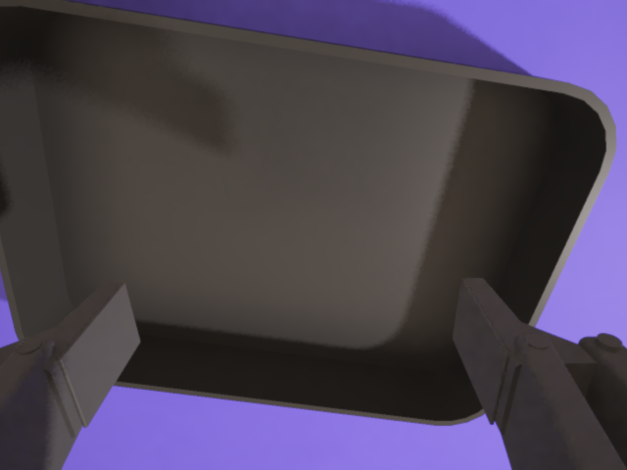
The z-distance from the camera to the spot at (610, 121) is 12.5 cm.
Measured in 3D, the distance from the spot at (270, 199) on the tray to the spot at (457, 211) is 8.1 cm.
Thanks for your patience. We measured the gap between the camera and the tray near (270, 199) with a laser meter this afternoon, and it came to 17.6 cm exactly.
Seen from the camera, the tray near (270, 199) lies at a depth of 17.6 cm.
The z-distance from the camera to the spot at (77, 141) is 16.9 cm.
